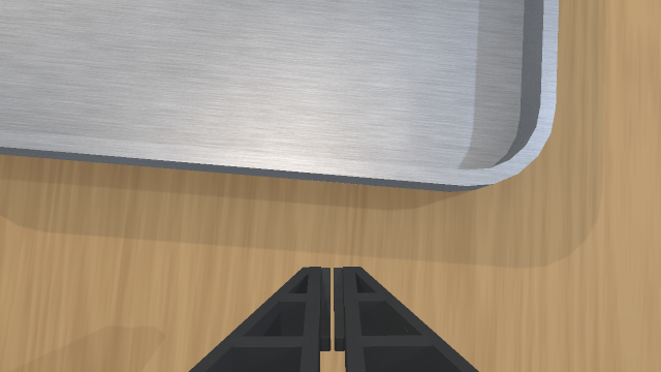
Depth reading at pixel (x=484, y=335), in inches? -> 7.7 in.
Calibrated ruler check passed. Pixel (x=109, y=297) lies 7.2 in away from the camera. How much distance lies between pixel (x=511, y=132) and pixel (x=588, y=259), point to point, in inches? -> 2.1 in
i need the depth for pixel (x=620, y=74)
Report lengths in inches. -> 8 in.
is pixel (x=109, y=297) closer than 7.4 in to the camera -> yes
